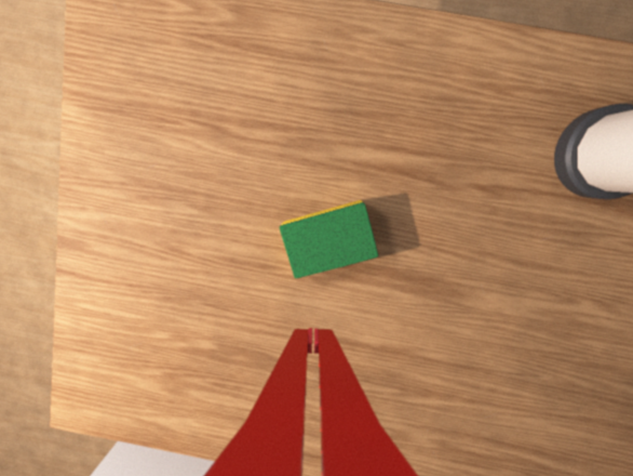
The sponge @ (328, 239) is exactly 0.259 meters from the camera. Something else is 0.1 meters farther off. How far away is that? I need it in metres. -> Going by the figure you gave, it's 0.359 meters.
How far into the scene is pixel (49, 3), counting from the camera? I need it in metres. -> It's 0.805 meters away.
